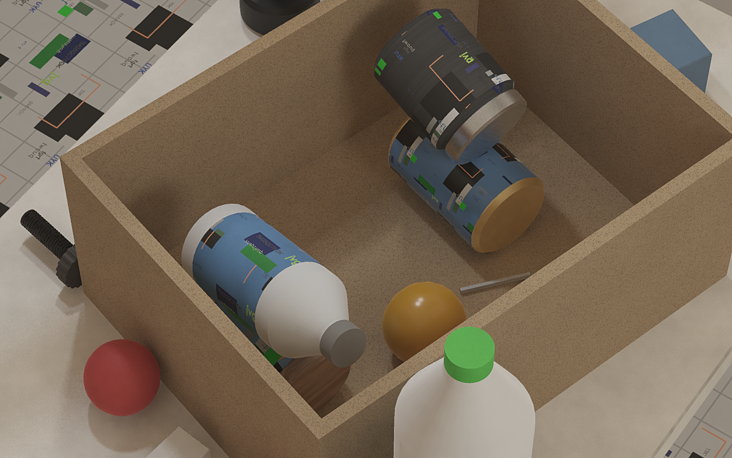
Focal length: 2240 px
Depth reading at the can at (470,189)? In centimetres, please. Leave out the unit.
171

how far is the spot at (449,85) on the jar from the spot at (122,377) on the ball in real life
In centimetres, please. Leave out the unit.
32

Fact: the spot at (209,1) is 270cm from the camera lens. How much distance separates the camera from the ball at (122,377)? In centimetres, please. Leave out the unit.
148

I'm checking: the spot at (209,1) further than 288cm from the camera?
No

